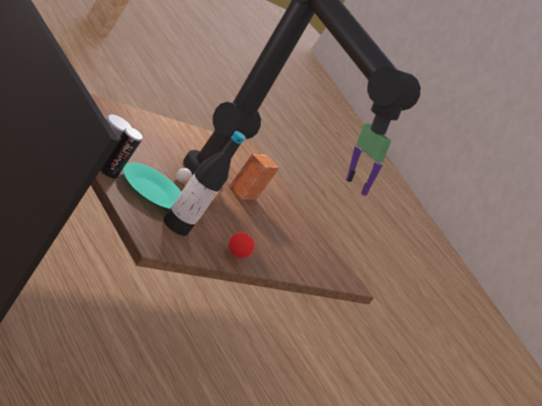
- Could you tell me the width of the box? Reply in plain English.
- Width-wise, the box comes in at 0.3 feet.
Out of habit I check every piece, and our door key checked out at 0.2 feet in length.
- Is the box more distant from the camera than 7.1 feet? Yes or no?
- Yes.
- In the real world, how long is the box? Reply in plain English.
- The true length of the box, not its pixel size, is 0.5 feet.
